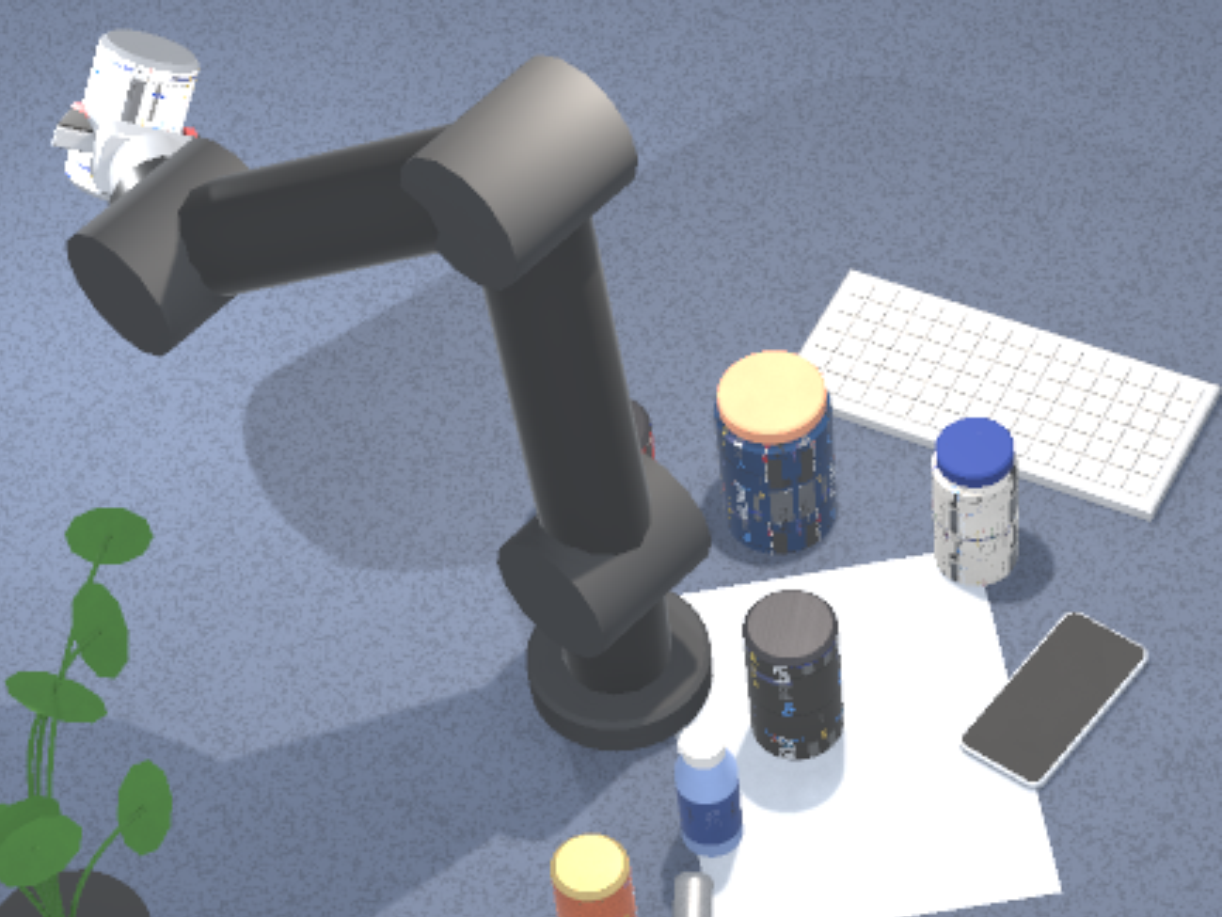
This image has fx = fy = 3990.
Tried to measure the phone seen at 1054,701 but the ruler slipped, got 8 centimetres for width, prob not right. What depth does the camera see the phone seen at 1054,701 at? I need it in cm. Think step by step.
True size: about 6.8 cm
Edge pixels: (1016, 669), (1087, 729)
Size in the image = sqrt((1087 - 1016)^2 + (729 - 669)^2) = 93 px
Distance from the camera = focal length * true size / size in the image = 3990 * 6.8 / 93 = 291.7 cm
